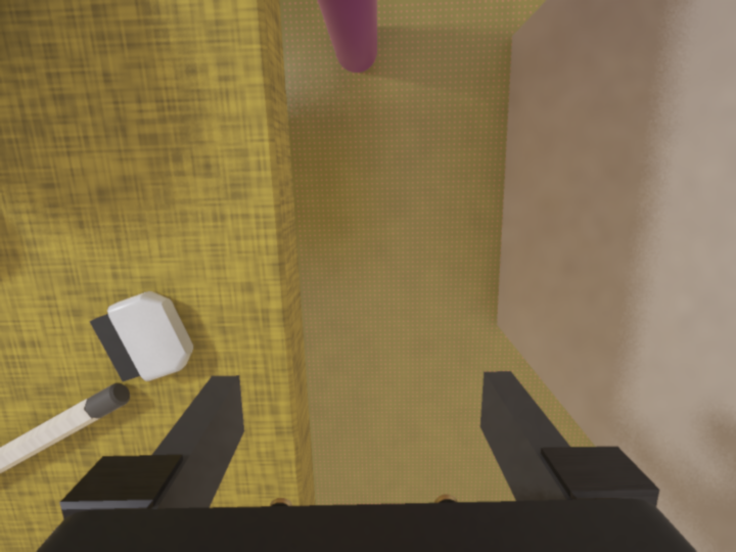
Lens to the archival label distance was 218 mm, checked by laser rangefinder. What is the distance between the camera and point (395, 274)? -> 971 mm.
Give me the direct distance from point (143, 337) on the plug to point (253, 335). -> 41 mm.
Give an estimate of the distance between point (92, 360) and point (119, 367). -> 18 mm.
